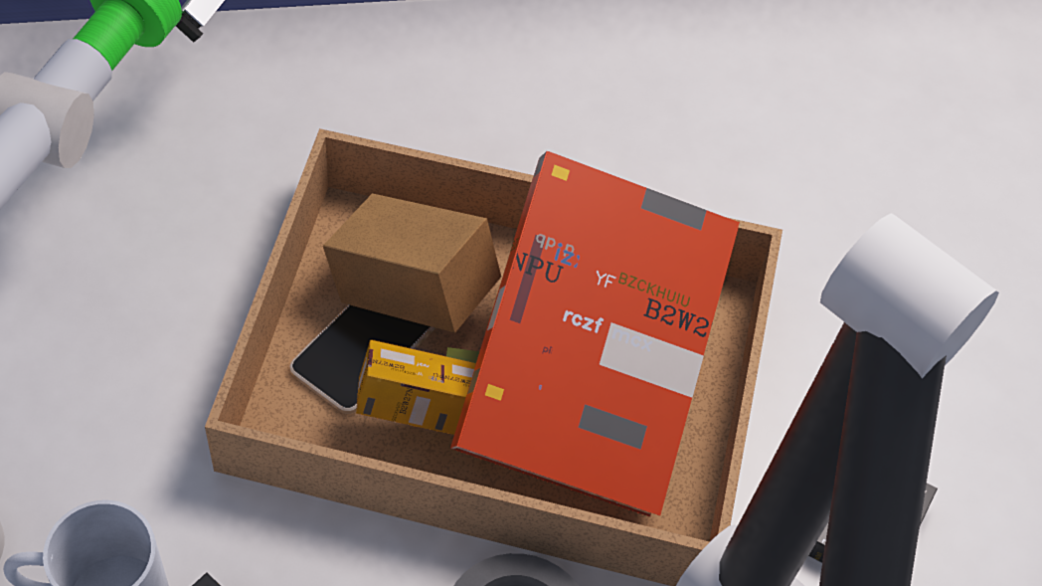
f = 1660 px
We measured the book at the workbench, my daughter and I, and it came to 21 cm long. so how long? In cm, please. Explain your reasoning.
Real size ≈ 21.0 cm, as given
Answer: 21.0 cm
